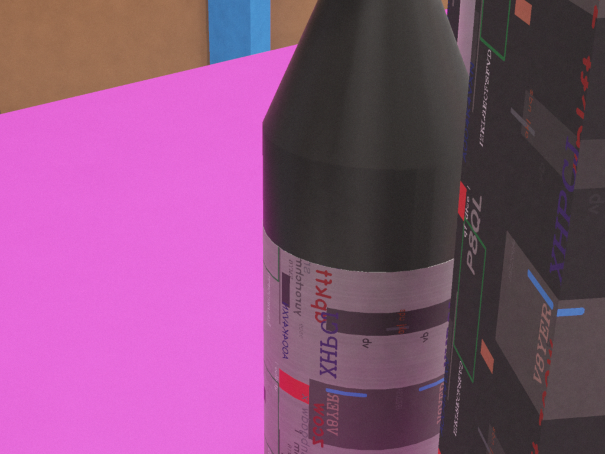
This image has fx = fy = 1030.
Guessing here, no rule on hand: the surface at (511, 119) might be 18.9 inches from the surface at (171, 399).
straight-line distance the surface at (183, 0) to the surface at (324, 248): 100.7 inches
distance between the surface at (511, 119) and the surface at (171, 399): 14.6 inches
